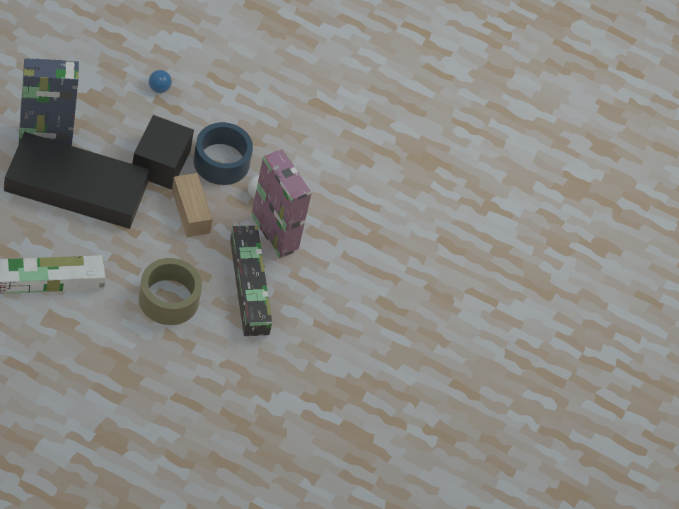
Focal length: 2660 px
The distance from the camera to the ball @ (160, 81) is 4.51 m.
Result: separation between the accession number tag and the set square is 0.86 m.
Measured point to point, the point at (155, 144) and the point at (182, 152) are 0.05 m apart.
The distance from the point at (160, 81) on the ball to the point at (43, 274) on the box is 0.45 m.
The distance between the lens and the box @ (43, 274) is 4.26 m.
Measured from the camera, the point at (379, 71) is 4.64 m away.
